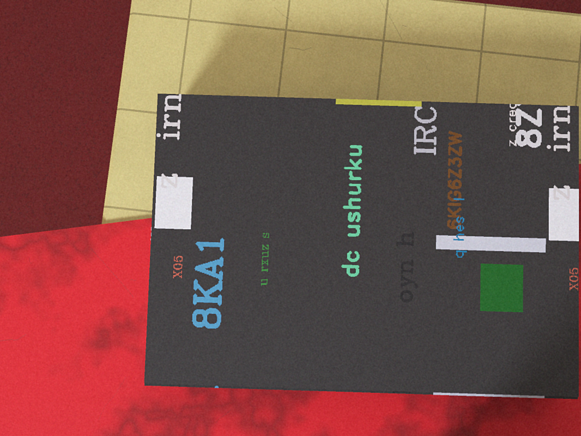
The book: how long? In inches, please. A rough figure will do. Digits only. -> 7
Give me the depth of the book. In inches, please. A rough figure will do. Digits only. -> 16
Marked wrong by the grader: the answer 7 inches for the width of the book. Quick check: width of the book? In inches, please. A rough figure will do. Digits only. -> 5
